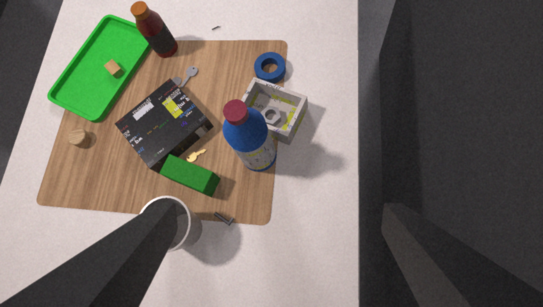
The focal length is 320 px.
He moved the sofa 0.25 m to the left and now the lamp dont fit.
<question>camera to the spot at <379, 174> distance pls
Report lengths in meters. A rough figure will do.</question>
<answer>1.19 m</answer>
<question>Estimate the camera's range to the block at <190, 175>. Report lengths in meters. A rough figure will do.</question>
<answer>0.52 m</answer>
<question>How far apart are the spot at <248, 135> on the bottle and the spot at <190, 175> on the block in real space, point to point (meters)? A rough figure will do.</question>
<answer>0.15 m</answer>
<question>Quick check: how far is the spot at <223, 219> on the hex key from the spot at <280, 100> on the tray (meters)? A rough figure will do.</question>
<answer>0.23 m</answer>
